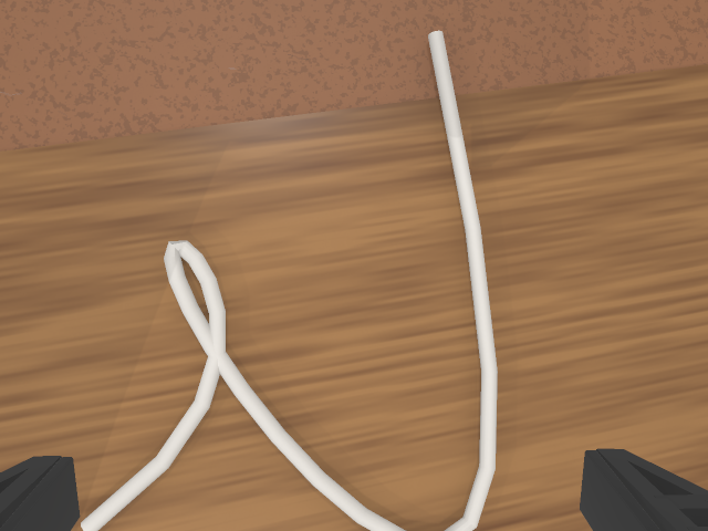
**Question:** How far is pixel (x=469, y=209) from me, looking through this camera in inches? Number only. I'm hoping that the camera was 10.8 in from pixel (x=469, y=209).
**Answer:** 8.4

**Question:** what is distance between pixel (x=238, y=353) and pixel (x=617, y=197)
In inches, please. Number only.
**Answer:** 6.1

